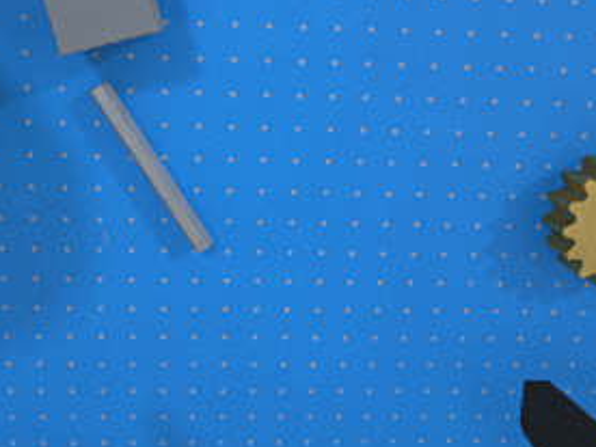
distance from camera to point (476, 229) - 193 mm.
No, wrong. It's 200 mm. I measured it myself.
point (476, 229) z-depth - 200 mm.
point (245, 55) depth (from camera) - 171 mm.
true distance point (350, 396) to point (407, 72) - 108 mm.
